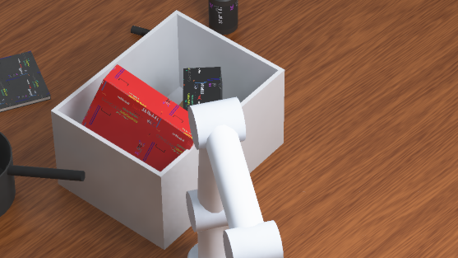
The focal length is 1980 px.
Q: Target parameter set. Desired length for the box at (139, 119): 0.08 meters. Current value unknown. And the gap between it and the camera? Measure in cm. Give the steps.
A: True size ~ 22.3 cm
Edge pixels: (97, 92), (190, 148)
Size in pixels = sqrt((190 - 97)**2 + (148 - 92)**2) = 109 px
Depth = focal length * true size / size in pixels = 1980 * 22.3 / 109 = 405.1 cm
